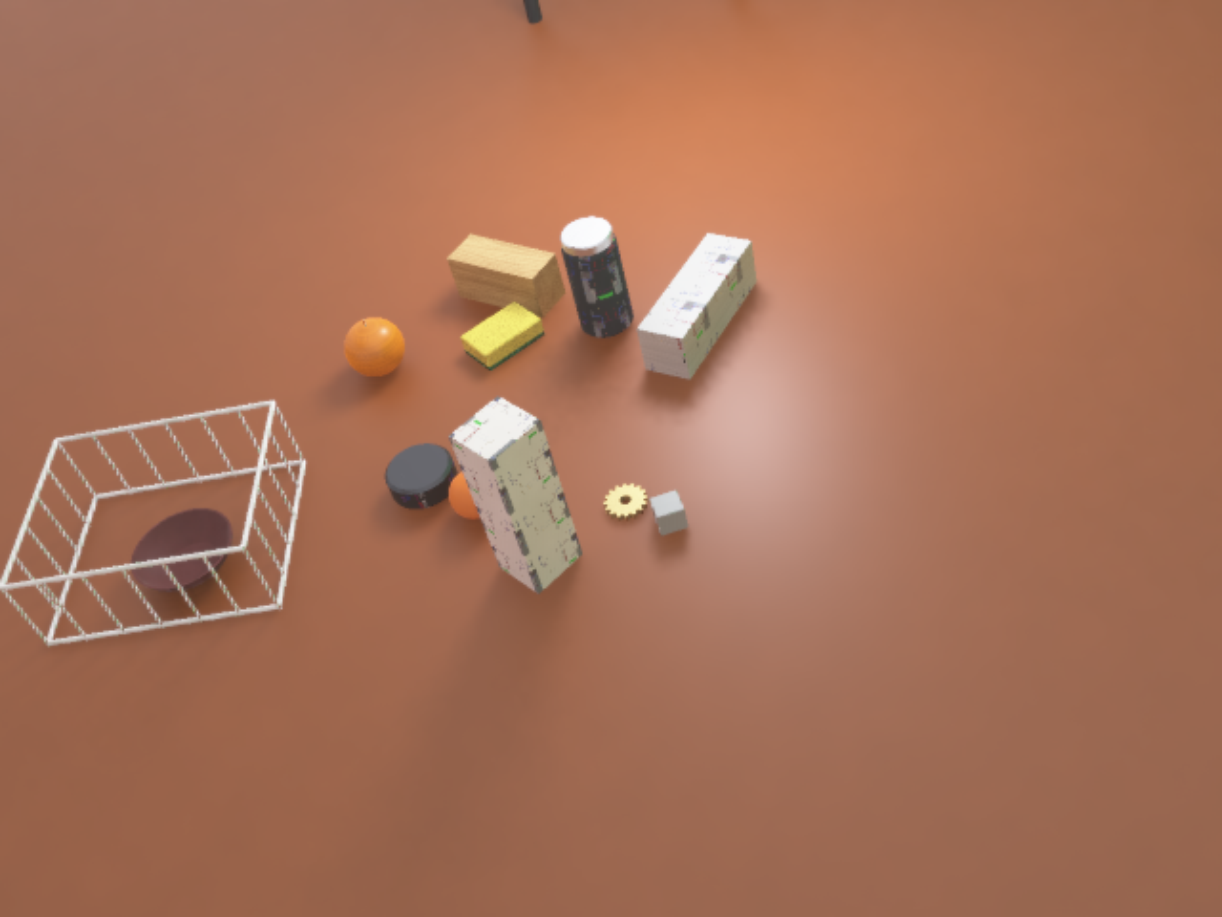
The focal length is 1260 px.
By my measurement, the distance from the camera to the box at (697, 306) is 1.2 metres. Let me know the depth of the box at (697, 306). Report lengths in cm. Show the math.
Depth = 120.0 cm (from the question)
No estimate is needed, so the answer is 120.0 cm.
